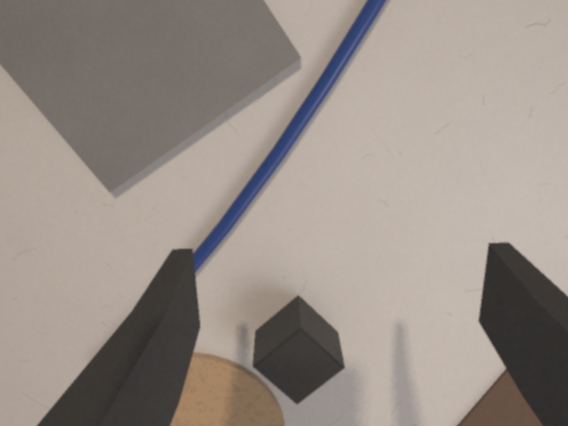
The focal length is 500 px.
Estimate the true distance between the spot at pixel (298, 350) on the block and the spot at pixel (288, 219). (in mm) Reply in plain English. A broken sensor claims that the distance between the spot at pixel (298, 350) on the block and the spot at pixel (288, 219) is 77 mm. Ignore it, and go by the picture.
Measured point to point, the spot at pixel (298, 350) on the block and the spot at pixel (288, 219) are 57 mm apart.
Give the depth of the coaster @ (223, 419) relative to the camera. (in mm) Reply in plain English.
The distance between the lens and the coaster @ (223, 419) is 261 mm.
